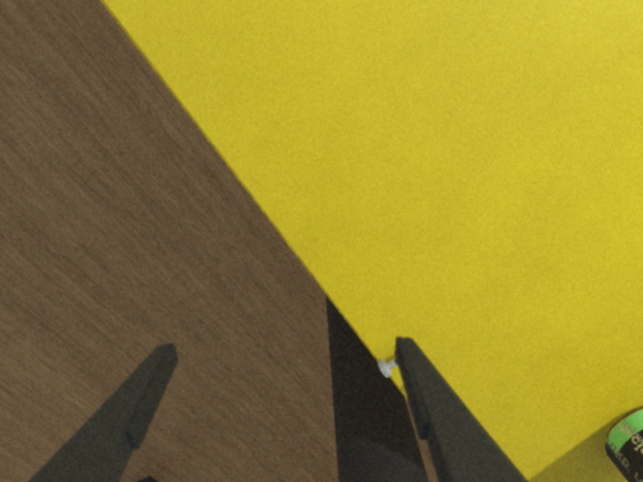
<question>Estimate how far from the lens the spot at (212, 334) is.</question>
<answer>122.5 cm</answer>
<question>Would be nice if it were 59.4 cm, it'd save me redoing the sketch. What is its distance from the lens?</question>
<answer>122.5 cm</answer>
